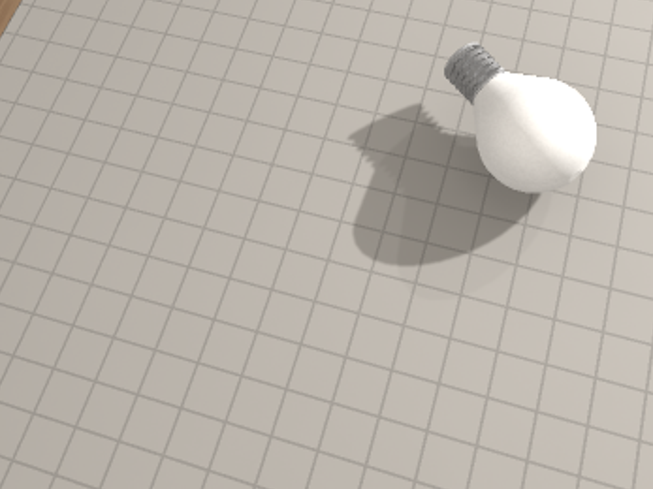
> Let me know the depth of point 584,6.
around 267 millimeters
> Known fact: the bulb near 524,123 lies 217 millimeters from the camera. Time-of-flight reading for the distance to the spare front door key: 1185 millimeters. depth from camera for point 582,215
around 239 millimeters
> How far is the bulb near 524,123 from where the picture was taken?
217 millimeters
